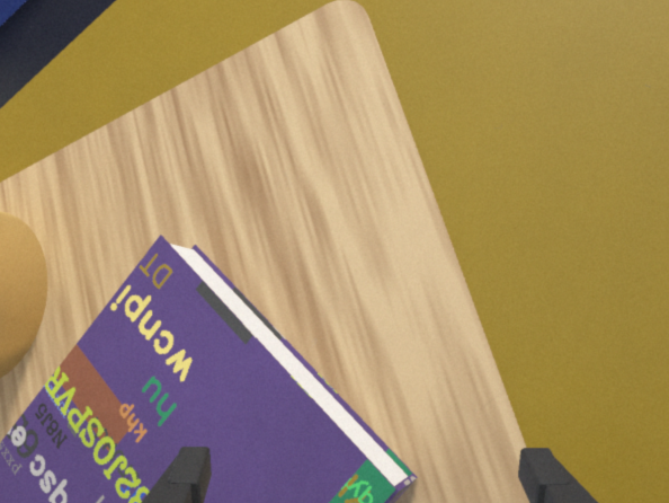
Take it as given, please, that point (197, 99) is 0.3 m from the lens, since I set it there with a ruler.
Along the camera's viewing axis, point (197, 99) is 0.3 m out.
